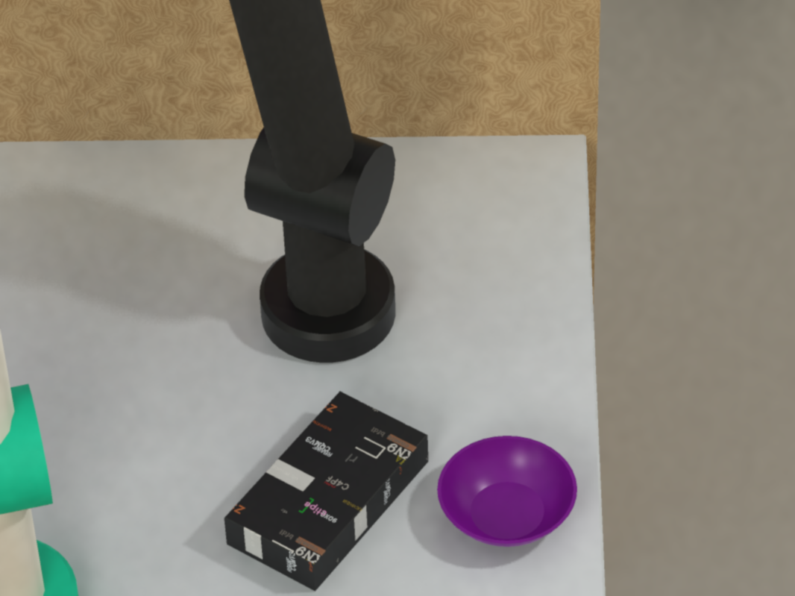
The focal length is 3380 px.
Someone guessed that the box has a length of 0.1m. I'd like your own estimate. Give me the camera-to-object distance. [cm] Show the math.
Actual size ~ 16.3 cm
Edge pixels: (262, 563), (390, 416)
Apparent size = sqrt((390 - 262)**2 + (563 - 416)**2) = 195 px
Depth = focal length * actual size / apparent size = 3380 * 16.3 / 195 = 282.5 cm
